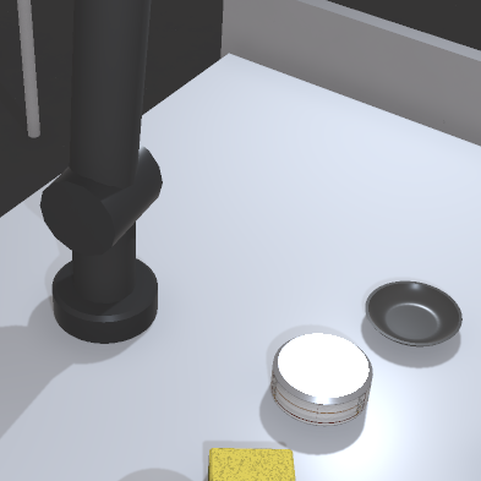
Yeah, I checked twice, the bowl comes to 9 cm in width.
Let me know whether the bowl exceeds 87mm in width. Yep.
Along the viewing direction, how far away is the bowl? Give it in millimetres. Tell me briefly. The camera is separated from the bowl by 1123mm.
